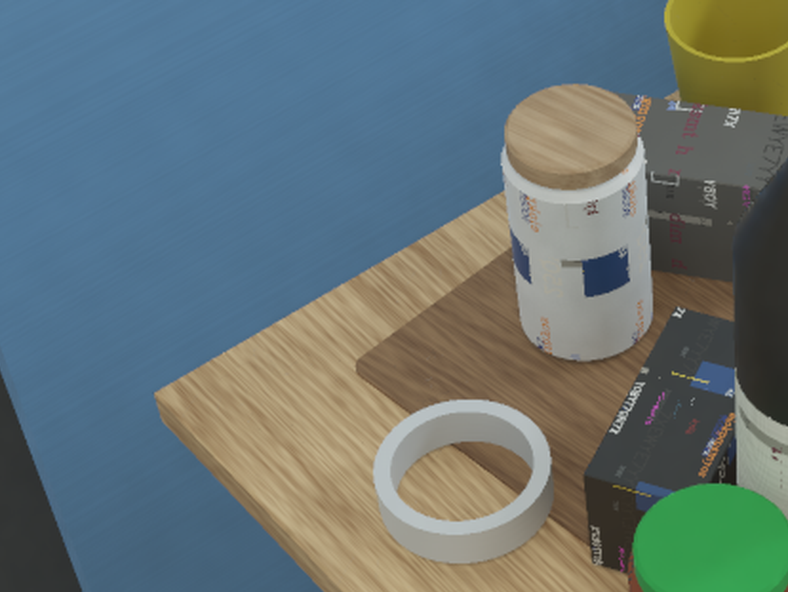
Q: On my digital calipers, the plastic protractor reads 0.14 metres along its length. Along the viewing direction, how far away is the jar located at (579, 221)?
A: The z-distance from the camera to the jar located at (579, 221) is 1.25 metres.
